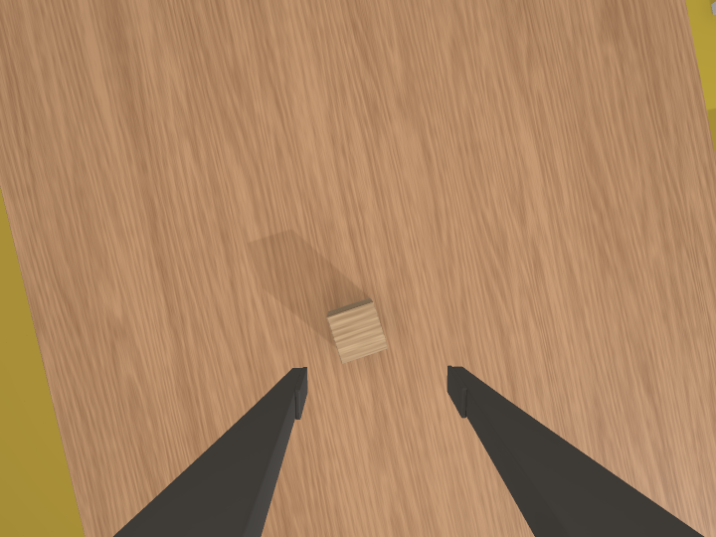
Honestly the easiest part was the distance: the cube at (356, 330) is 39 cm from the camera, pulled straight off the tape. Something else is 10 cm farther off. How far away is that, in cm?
That comes to 49 cm.
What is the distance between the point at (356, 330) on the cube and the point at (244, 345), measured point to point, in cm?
13.8 cm
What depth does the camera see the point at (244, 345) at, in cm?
Depth: 43.6 cm.
